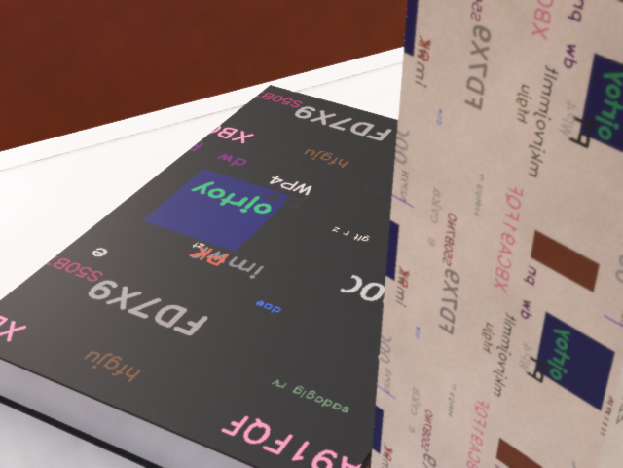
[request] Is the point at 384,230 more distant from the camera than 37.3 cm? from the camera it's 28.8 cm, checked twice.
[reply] no
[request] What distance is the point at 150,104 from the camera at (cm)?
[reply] 82.7
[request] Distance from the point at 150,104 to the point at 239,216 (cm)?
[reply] 55.3
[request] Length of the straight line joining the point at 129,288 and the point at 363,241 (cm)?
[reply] 6.1
